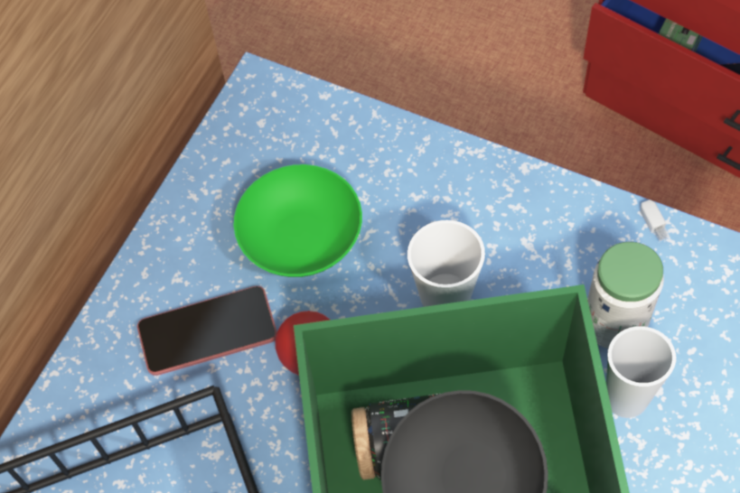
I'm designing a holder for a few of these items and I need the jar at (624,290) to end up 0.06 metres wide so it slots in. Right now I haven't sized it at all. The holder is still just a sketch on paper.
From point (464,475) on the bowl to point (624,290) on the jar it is 0.27 metres.
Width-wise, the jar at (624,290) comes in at 0.07 metres.
